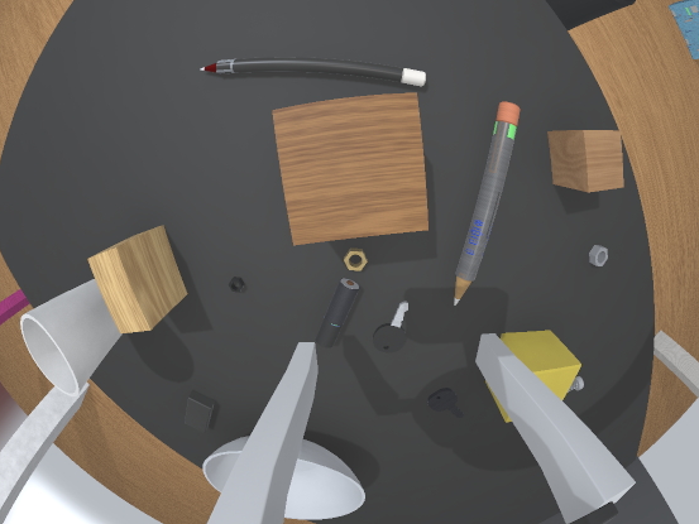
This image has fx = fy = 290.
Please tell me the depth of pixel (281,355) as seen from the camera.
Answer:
roughly 21.7 cm
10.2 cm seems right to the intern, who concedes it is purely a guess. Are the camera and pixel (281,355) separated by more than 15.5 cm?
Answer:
yes
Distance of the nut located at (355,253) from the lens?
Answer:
roughly 18 cm
